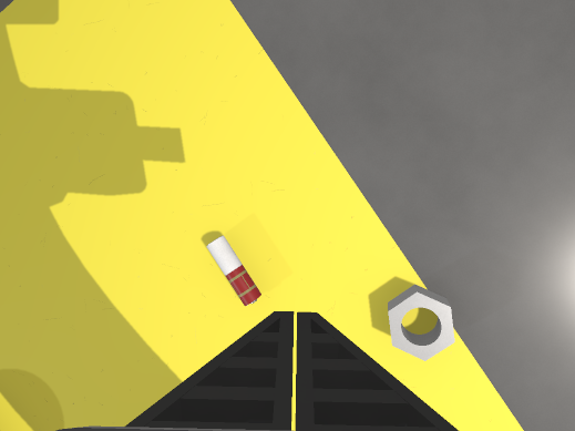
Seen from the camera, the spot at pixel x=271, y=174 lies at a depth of 327 mm.
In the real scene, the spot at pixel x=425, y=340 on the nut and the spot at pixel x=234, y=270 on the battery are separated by 134 mm, point to point.
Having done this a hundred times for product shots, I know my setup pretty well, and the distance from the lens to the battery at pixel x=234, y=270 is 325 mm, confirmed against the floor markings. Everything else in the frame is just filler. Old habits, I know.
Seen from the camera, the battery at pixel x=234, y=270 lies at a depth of 325 mm.
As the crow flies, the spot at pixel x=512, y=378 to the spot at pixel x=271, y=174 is 209 mm.
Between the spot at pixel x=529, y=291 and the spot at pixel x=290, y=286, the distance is 156 mm.
